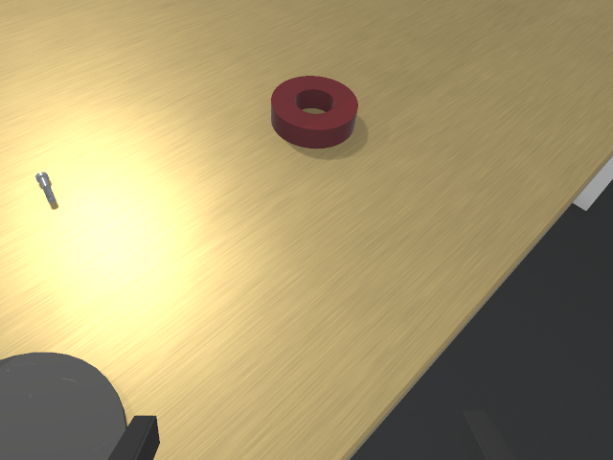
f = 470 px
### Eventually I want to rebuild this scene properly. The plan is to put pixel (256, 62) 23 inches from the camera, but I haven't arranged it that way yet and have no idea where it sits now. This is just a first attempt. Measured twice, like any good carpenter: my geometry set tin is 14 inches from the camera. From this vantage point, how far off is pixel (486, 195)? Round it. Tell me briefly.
14 inches, roughly.

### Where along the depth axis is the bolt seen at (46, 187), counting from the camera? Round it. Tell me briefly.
It's roughly 13 inches from the lens.

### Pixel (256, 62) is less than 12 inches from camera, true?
no

